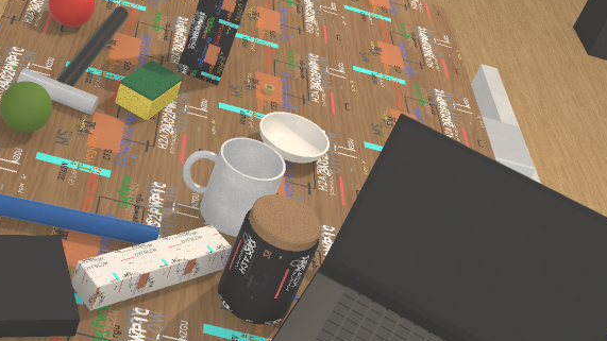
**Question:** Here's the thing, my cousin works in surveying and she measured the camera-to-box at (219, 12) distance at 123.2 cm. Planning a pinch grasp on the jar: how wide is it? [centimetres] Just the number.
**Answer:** 6.9

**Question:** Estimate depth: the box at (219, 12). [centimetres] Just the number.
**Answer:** 123.2

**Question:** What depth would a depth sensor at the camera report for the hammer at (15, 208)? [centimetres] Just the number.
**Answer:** 95.6

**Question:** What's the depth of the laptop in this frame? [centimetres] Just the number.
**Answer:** 101.9

